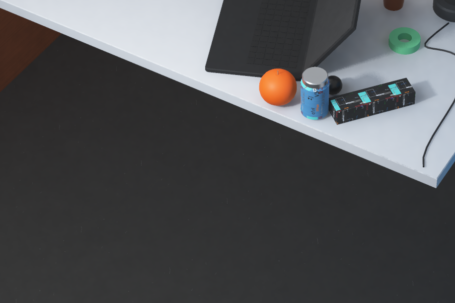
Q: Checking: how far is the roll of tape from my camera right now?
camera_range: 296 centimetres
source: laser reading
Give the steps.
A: Depth = 296.0 cm (given)
There's nothing to calculate: the depth is 296.0 cm.
